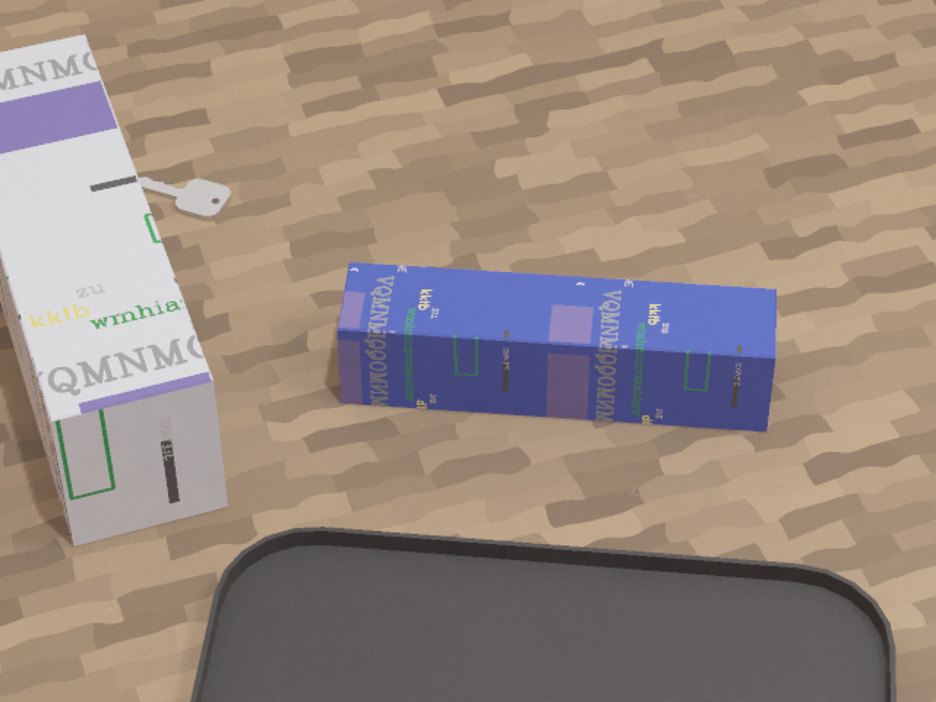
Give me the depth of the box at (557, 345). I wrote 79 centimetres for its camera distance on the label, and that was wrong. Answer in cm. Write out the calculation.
True span: about 5.8 cm
Endpoints: (551, 416), (560, 276)
Span in pixels = sqrt((560 - 551)^2 + (416 - 276)^2) = 140 px
Focal length: about 2500 px
Distance from the camera = focal length * true span / span in pixels = 2500 * 5.8 / 140 = 103.6 cm
